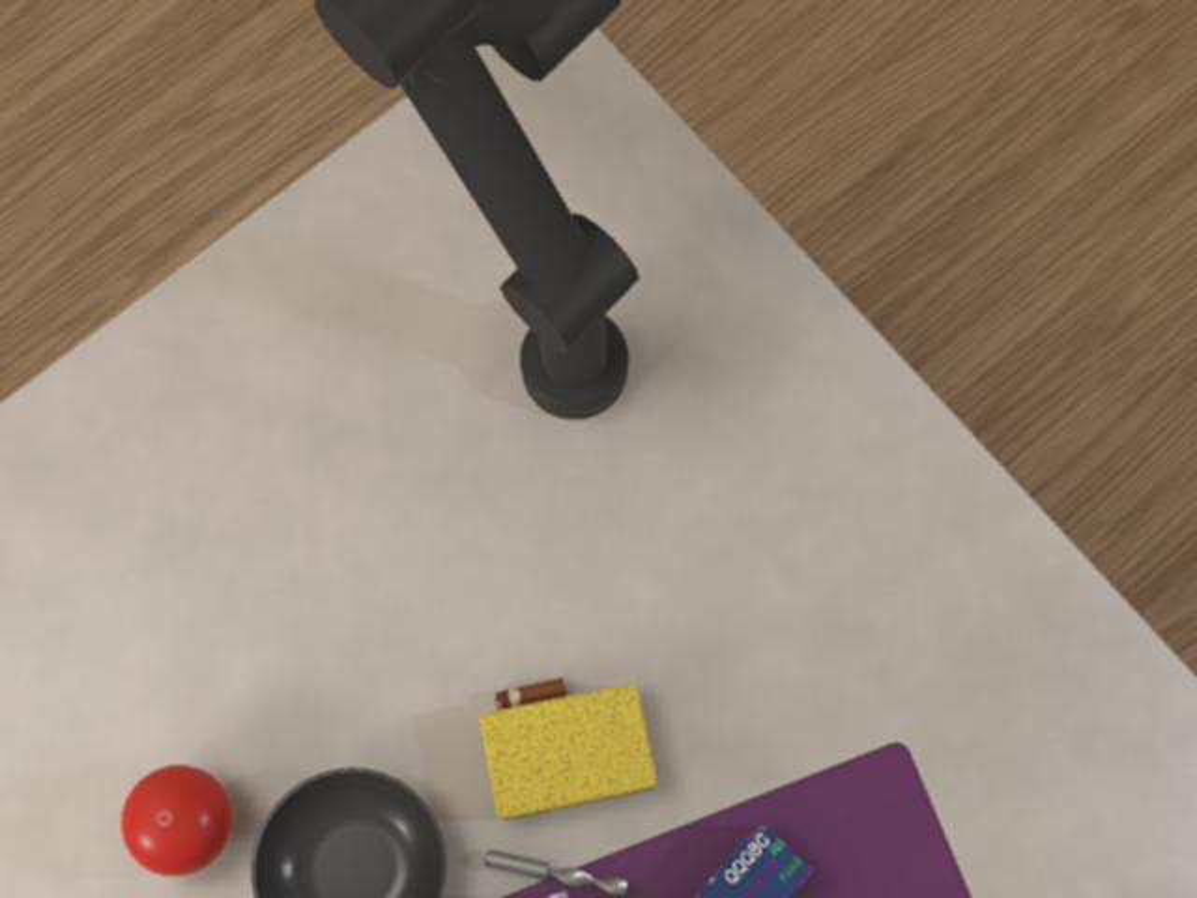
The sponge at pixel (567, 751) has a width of 0.07m.
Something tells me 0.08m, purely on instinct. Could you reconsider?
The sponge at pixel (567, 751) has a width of 0.07m.
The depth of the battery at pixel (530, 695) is 1.2m.
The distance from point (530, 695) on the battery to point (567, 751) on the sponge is 0.05m.
